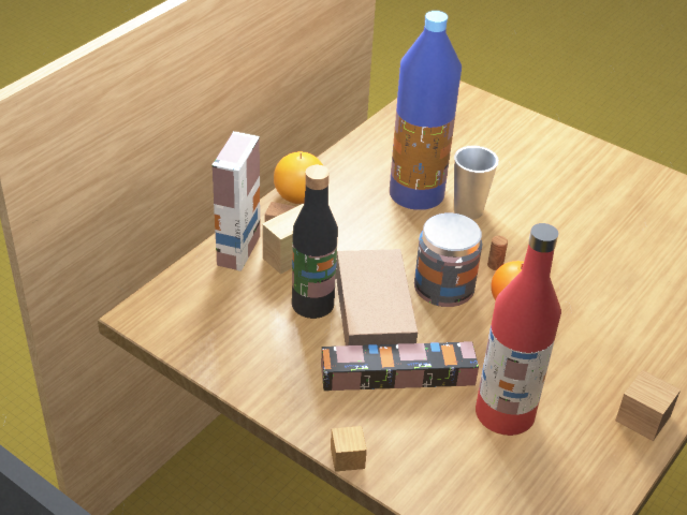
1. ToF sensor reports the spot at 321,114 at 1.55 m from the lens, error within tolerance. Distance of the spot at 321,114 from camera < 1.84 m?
yes
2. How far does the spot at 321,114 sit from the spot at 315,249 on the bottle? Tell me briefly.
0.51 m
